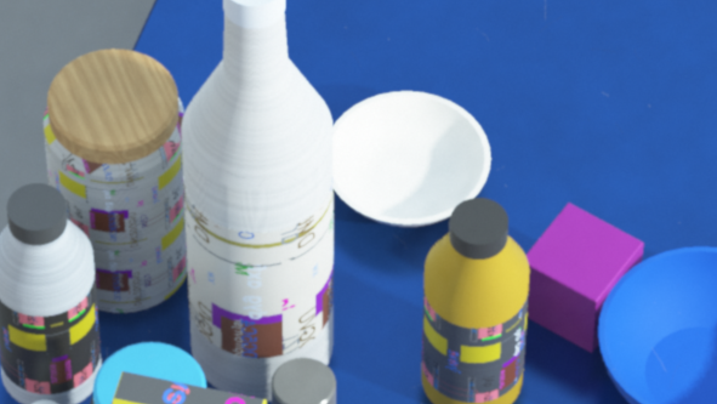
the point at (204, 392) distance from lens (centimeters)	203
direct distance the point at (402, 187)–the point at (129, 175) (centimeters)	21
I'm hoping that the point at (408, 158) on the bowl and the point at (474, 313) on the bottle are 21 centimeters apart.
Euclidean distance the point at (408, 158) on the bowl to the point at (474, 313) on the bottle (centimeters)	20
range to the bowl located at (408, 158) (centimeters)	237
